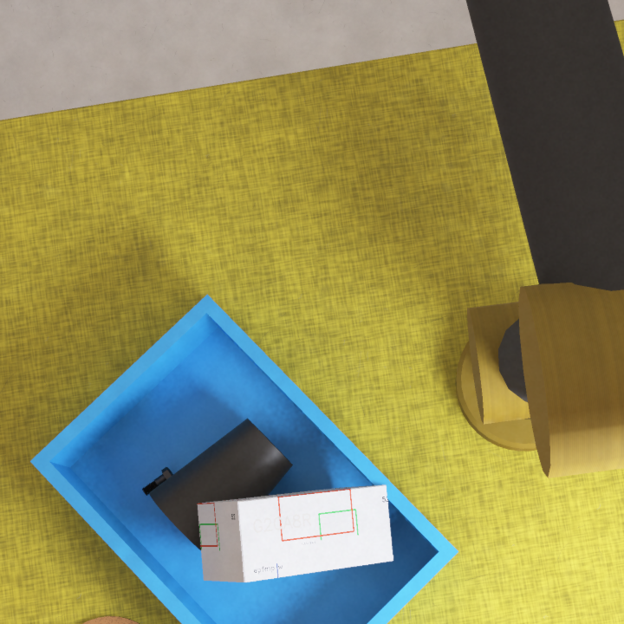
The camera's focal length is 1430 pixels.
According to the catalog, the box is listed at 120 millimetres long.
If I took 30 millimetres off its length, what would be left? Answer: 90 millimetres
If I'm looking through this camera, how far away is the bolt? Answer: 973 millimetres
